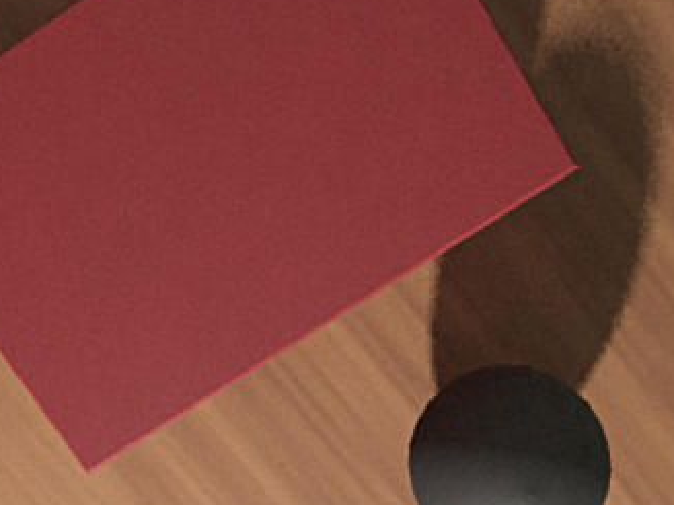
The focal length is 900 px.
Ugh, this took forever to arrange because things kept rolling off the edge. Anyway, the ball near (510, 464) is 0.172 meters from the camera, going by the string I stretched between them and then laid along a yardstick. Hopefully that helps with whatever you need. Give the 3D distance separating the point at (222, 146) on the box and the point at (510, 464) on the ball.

0.082 meters

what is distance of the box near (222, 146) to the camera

0.149 meters

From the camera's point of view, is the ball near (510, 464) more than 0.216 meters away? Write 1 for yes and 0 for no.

0

